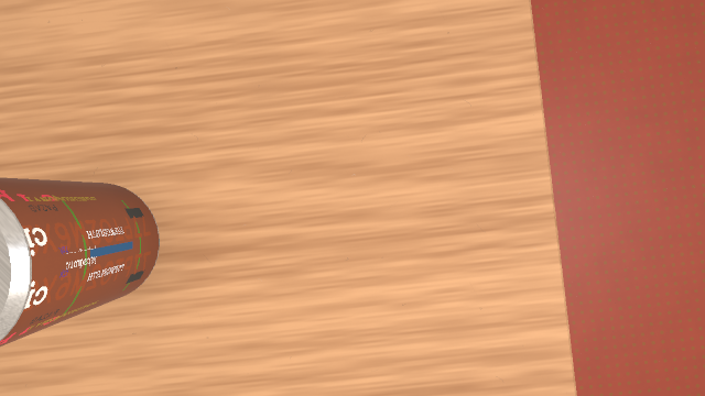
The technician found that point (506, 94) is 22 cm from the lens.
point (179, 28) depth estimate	22.6 cm
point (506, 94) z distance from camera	22 cm
